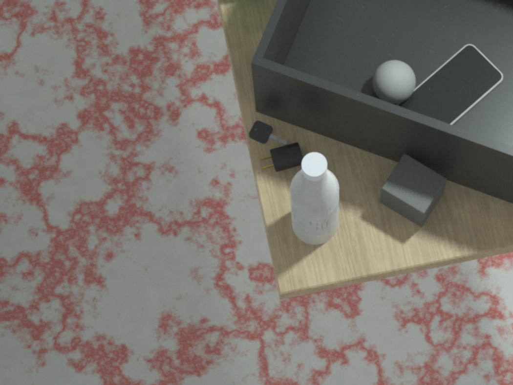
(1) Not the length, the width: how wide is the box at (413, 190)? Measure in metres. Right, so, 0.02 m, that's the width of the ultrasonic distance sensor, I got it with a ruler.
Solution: ~0.07 m.
